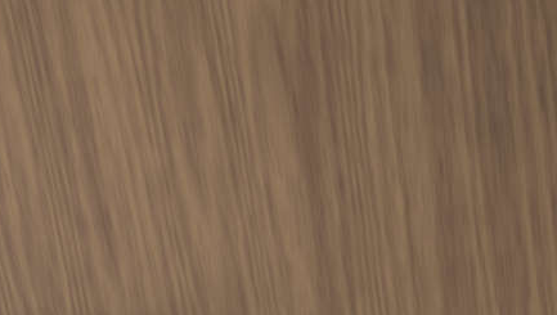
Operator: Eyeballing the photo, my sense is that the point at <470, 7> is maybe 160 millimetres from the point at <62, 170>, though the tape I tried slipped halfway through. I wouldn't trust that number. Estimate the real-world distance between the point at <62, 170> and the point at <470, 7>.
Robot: Roughly 136 millimetres
